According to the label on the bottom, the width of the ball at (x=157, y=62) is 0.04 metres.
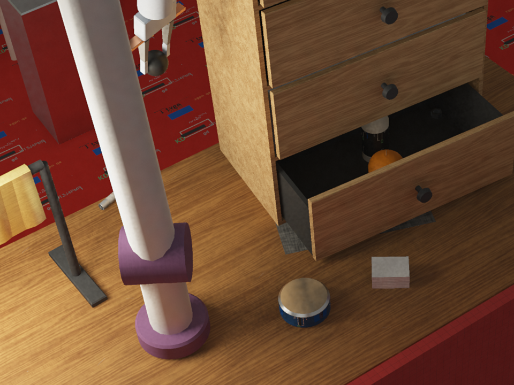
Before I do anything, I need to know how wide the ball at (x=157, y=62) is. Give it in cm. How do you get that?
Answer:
Physical span = 4.0 cm (as stated)
So the width is 4.0 cm.
